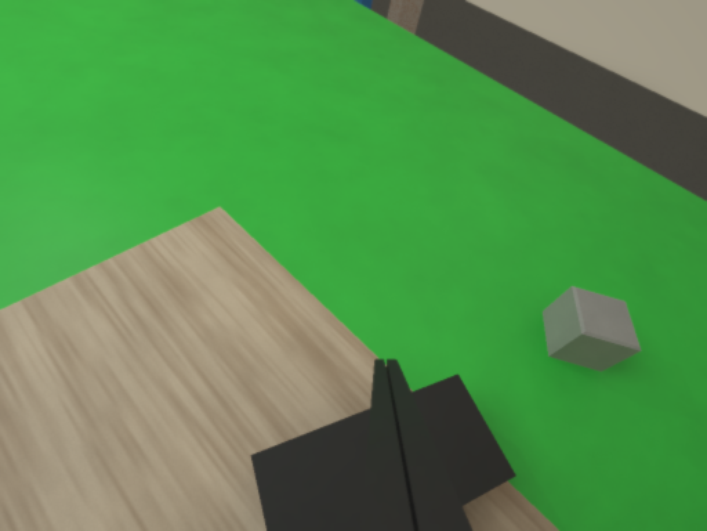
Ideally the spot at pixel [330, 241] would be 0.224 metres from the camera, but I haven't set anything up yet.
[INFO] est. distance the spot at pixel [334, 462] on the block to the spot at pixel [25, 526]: 0.12 metres.
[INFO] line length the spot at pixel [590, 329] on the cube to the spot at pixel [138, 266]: 0.262 metres.
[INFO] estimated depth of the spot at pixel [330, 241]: 0.247 metres.
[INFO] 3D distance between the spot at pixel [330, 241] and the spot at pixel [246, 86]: 0.216 metres.
